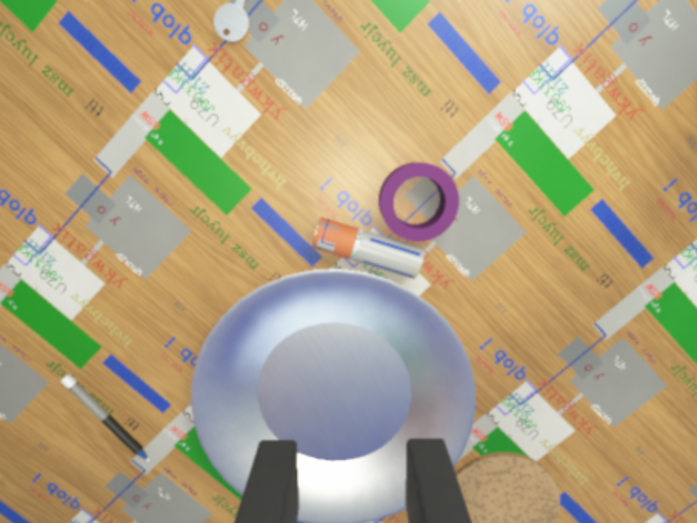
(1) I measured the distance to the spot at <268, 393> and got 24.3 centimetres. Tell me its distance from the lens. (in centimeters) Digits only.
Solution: 24.3
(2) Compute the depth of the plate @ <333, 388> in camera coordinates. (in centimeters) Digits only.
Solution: 24.2
